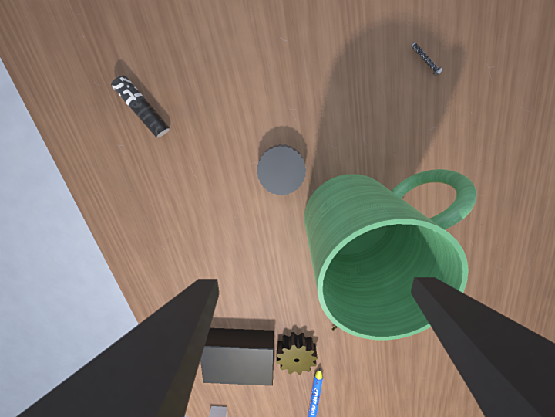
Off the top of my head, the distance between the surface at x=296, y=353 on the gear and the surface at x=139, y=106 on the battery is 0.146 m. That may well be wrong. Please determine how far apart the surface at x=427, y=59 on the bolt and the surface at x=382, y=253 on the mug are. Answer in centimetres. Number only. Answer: 16.4
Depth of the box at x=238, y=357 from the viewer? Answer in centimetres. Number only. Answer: 28
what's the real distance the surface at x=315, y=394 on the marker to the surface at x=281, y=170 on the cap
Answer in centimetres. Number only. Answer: 30.3
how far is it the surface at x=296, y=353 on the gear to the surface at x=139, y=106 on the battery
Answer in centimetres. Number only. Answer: 29.9
